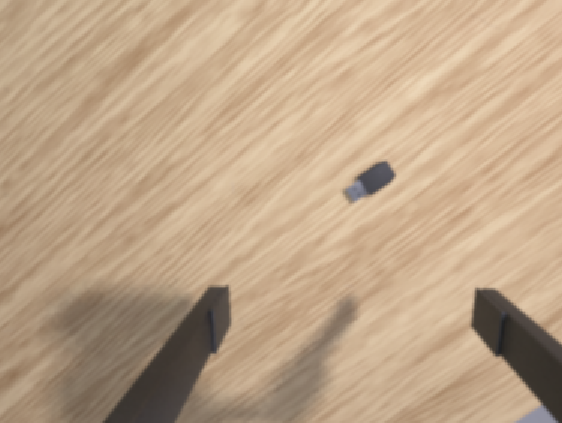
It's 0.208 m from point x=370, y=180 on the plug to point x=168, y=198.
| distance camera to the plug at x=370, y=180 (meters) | 0.286 |
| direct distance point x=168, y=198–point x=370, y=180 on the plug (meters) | 0.208 |
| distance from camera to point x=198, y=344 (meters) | 0.143 |
